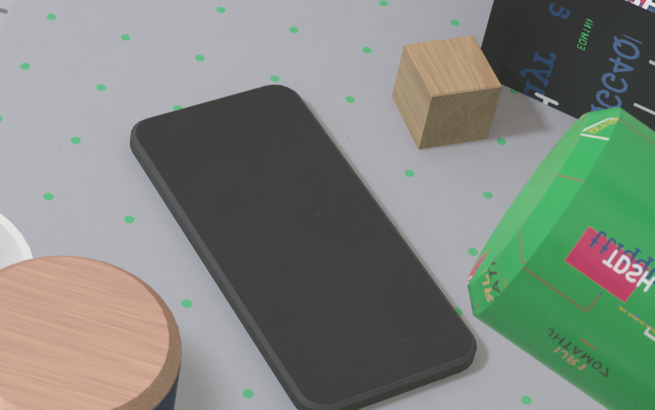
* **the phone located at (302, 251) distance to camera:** 30 inches
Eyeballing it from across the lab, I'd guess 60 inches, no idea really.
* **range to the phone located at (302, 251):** 30 inches
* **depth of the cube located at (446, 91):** 31 inches
